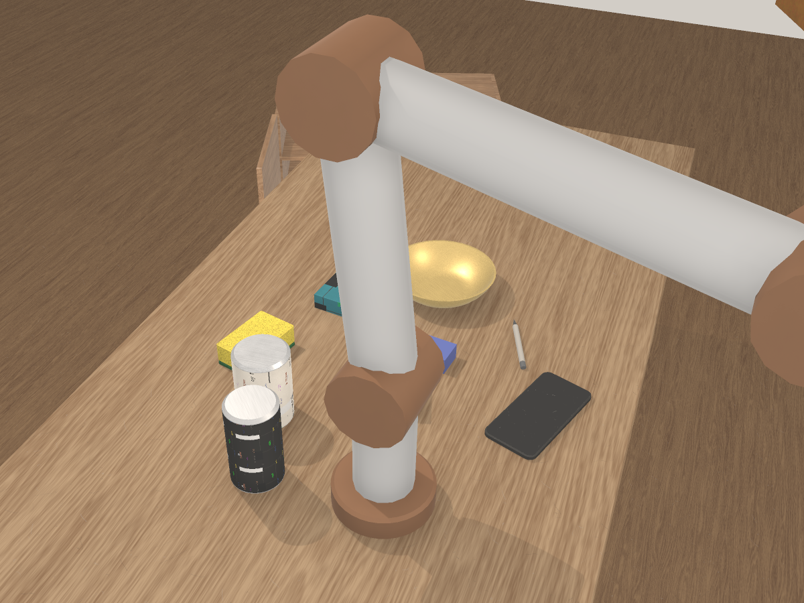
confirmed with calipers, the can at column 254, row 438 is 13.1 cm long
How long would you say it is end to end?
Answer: 13.1 cm
